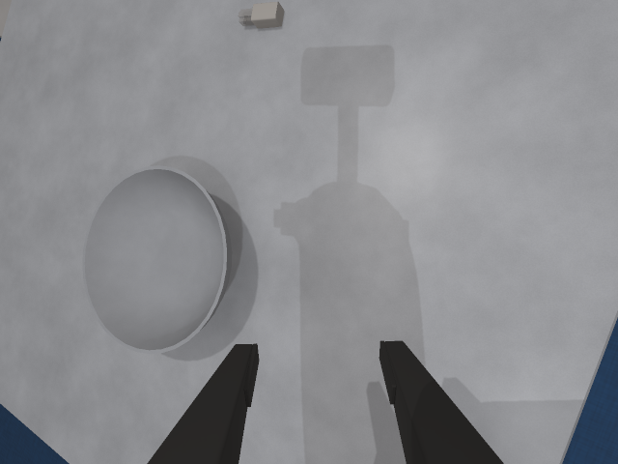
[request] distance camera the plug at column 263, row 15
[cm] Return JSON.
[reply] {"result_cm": 31.6}
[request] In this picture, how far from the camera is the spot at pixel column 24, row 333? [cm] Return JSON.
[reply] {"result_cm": 42.4}
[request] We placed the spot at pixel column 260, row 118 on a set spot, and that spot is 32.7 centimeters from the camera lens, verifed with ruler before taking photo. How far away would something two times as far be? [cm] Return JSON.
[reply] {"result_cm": 65.4}
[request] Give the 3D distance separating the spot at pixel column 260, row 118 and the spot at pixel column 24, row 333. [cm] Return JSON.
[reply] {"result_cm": 38.3}
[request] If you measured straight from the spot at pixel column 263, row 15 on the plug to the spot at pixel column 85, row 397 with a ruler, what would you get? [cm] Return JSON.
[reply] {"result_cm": 42.3}
